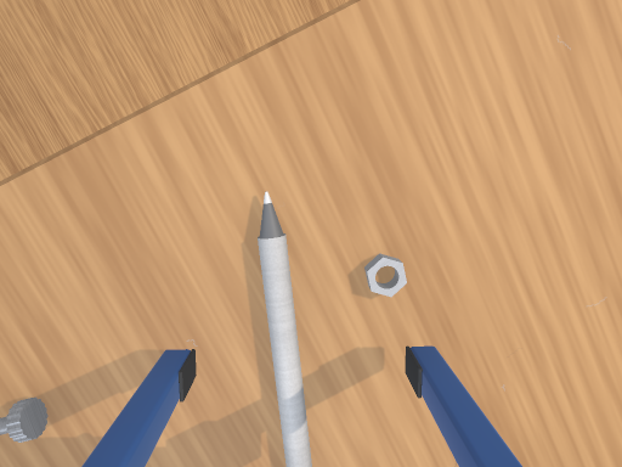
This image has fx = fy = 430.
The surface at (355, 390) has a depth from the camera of 6.4in.
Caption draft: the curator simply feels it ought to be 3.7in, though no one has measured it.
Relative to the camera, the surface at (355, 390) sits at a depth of 6.4in.
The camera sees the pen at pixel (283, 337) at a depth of 5.8in.
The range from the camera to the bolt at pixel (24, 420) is 5.9in.
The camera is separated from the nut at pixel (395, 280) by 6in.
